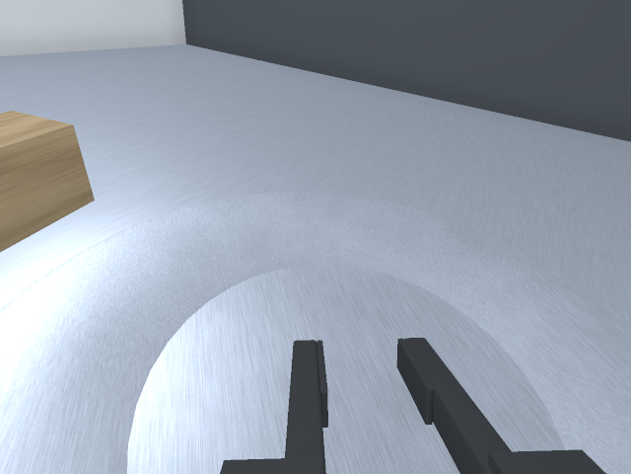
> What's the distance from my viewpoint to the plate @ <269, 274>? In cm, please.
16.5 cm, roughly.
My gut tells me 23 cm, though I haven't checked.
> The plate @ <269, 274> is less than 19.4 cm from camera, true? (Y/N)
Y
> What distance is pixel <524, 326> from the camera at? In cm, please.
Maybe 14.8 cm.
